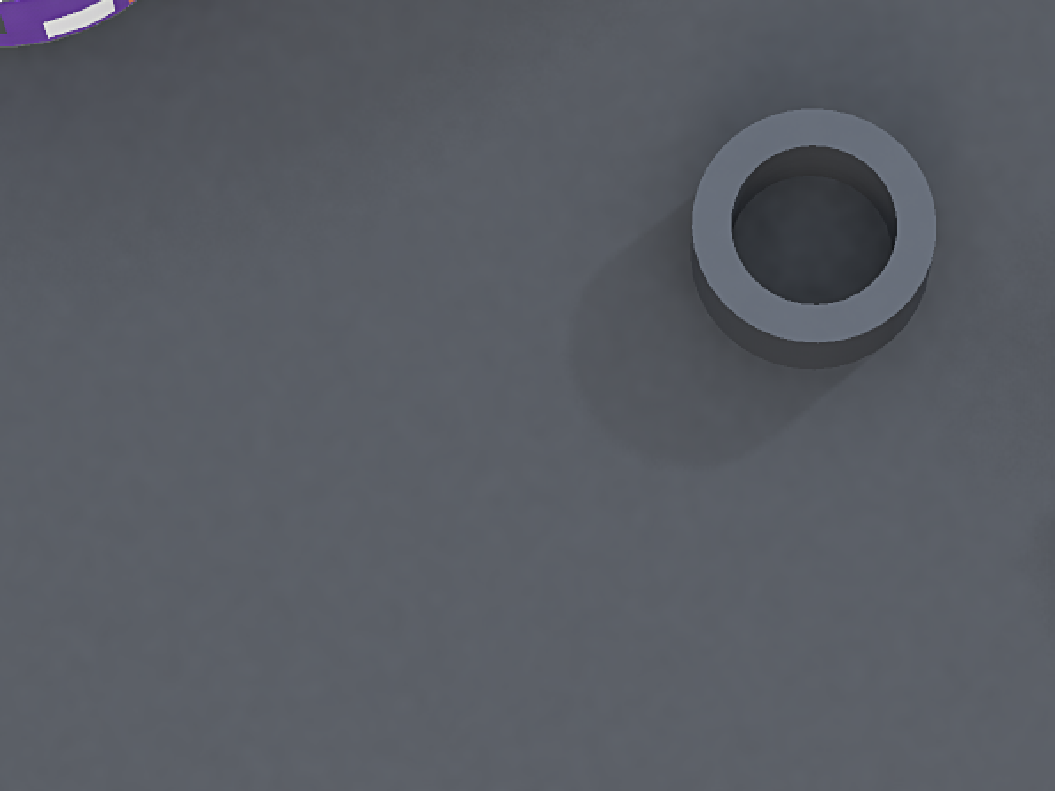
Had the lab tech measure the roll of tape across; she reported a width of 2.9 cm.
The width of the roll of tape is 2.9 cm.
